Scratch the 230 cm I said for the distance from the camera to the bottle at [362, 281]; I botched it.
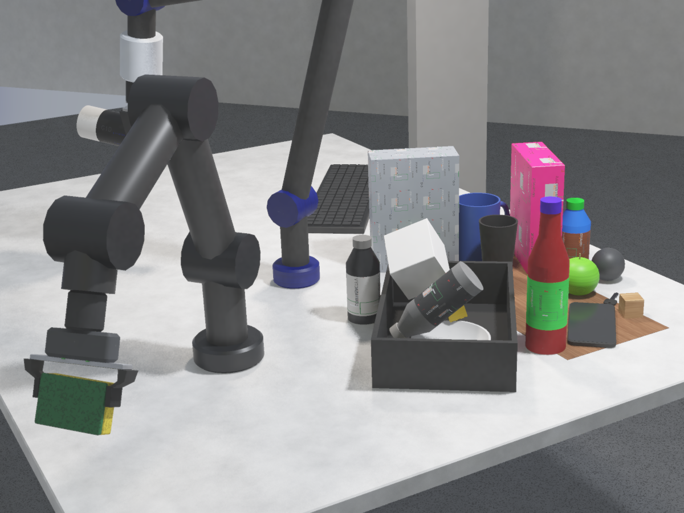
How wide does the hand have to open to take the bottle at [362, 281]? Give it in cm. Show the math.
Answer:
Distance ≈ 167.5 cm
Opposite edges: (346, 280), (379, 279)
Apparent size = √((379 − 346)² + (280 − 279)²) = 33 px
Focal length ≈ 1060 px
Actual size = distance × apparent size ÷ focal length = 167.5 × 33 ÷ 1060 = 5.2 cm
